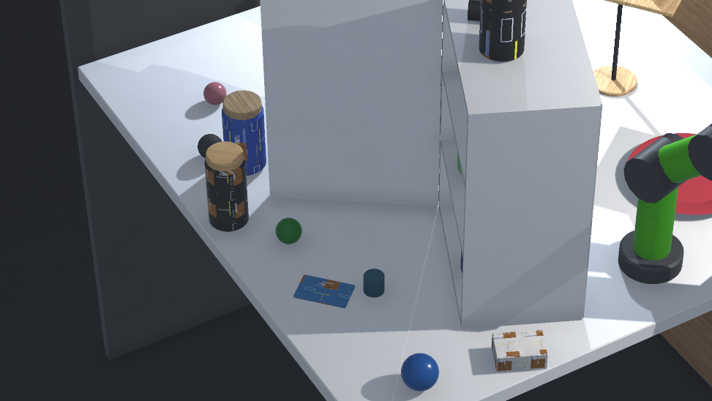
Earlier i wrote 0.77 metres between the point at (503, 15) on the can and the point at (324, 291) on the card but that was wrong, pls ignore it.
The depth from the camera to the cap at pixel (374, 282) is 3.21 metres.
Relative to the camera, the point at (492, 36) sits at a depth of 2.96 metres.
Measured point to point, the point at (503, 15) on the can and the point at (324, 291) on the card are 0.57 metres apart.
